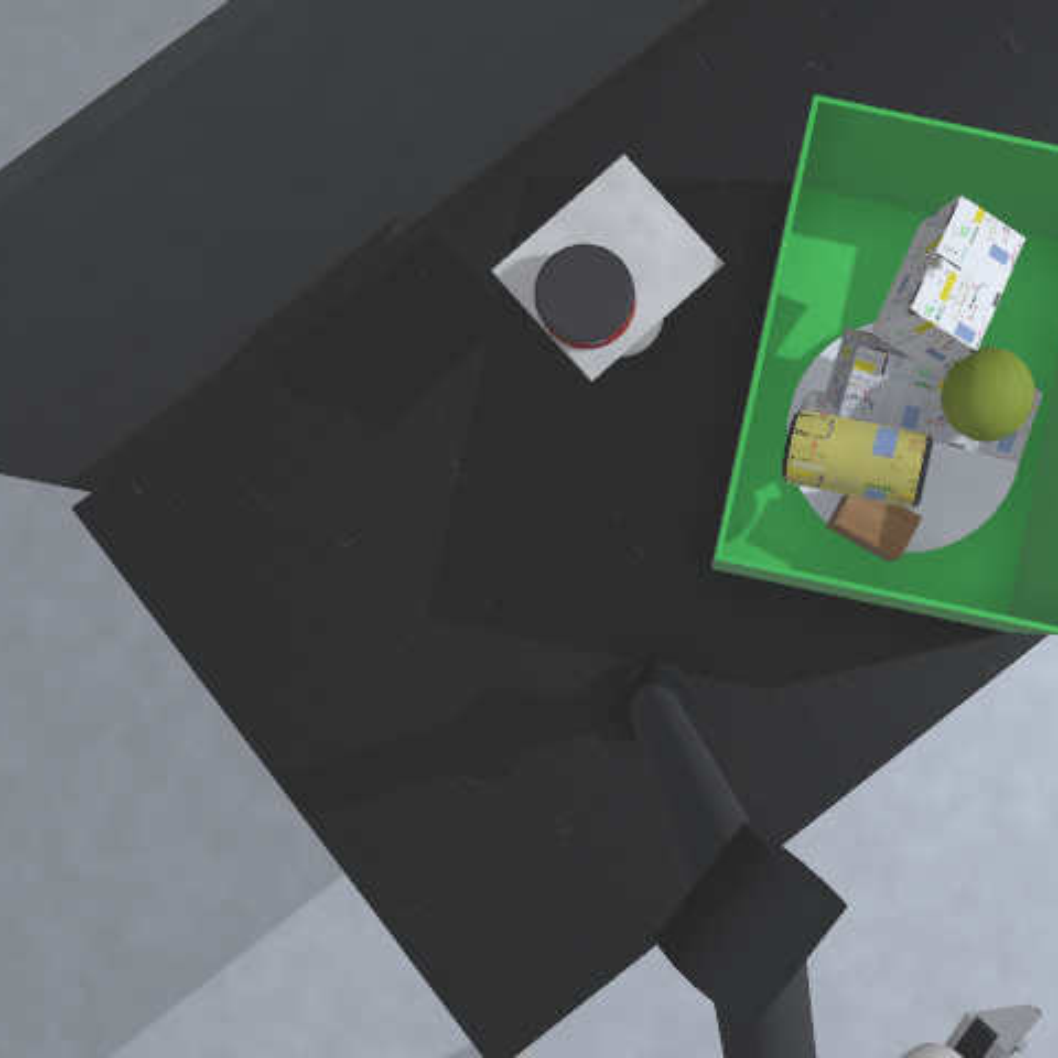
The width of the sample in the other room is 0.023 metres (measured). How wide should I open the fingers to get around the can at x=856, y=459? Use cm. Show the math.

Distance from the camera ≈ 112.4 cm
Endpoints: (848, 495), (863, 422)
Span in the image = √((863 - 848)² + (495 - 422)²) = 75 px
Focal length ≈ 1310 px
Physical span = distance from the camera × span in the image / focal length = 112.4 × 75 / 1310 = 6.4 cm
